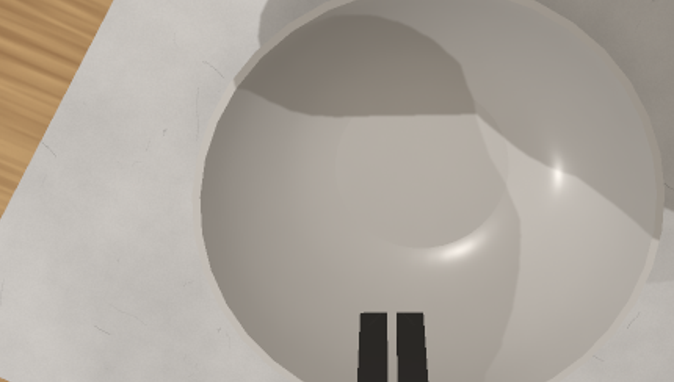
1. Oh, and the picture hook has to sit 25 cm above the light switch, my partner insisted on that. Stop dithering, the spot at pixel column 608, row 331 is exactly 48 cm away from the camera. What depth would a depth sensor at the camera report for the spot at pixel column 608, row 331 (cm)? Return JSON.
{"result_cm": 48}
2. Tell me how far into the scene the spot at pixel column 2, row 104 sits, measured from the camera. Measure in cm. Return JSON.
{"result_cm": 52.1}
